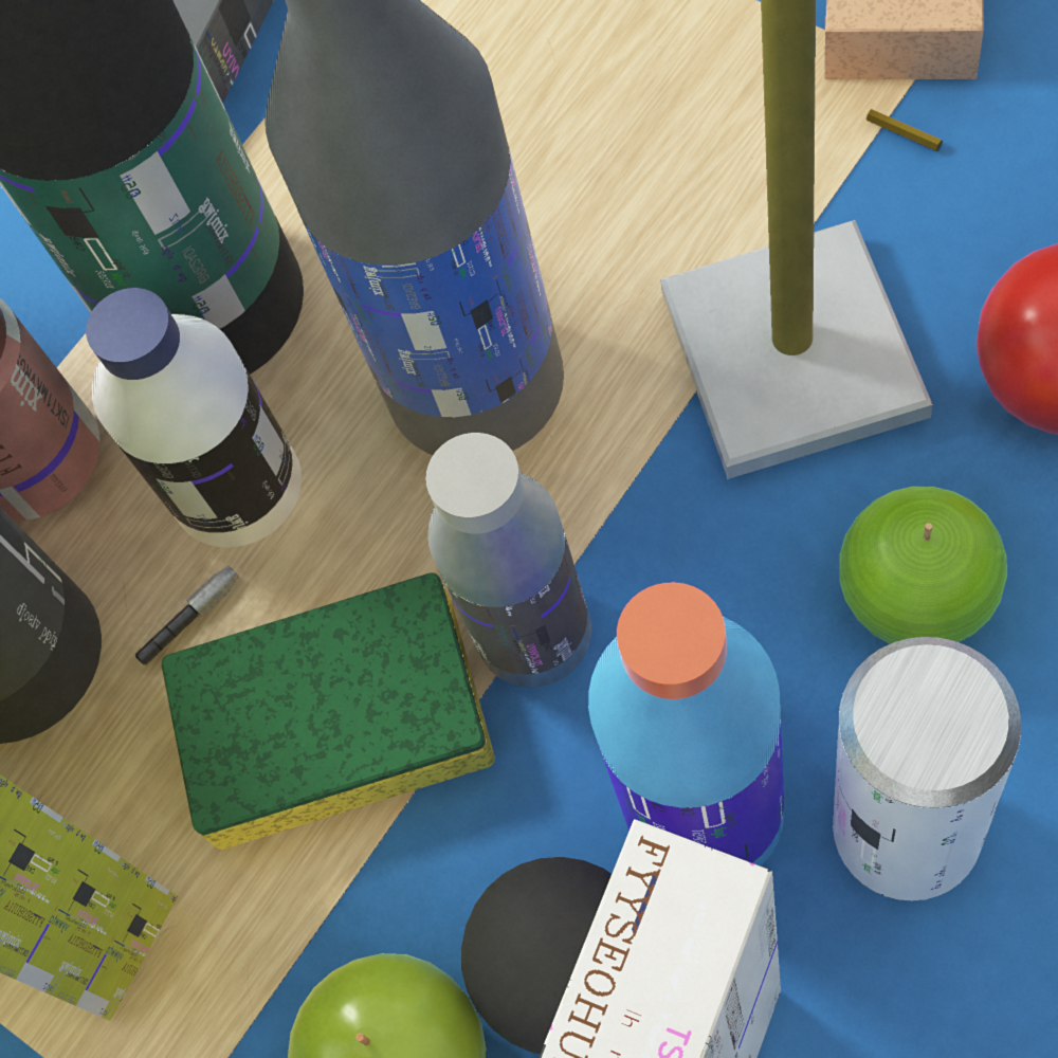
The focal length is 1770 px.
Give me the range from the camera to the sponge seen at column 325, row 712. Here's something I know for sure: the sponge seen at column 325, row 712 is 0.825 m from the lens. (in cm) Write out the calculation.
Depth = 82.5 cm, as given
Answer: 82.5 cm
